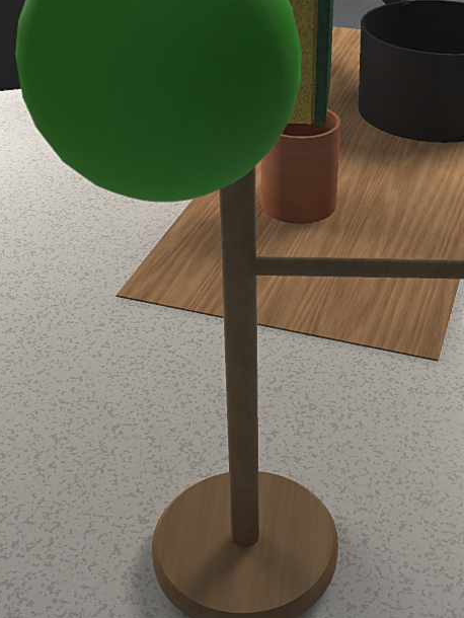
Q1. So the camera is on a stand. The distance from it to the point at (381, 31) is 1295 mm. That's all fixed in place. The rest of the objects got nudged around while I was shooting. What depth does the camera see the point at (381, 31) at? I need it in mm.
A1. 1295 mm.

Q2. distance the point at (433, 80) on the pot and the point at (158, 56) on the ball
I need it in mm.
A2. 976 mm.

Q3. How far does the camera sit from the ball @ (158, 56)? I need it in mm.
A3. 238 mm.

